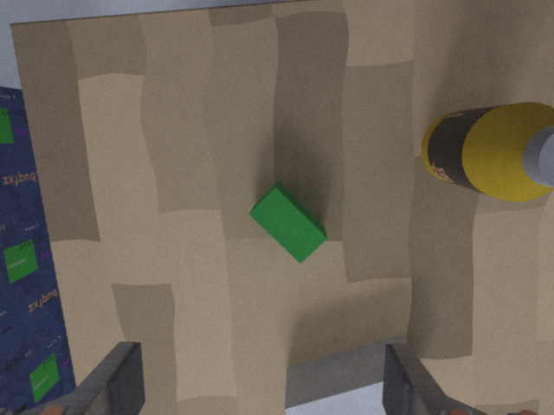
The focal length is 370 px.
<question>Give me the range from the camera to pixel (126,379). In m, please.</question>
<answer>0.103 metres</answer>
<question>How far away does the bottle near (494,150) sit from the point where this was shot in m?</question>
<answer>0.196 metres</answer>
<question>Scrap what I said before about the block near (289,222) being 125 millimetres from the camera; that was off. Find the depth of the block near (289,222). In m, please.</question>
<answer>0.272 metres</answer>
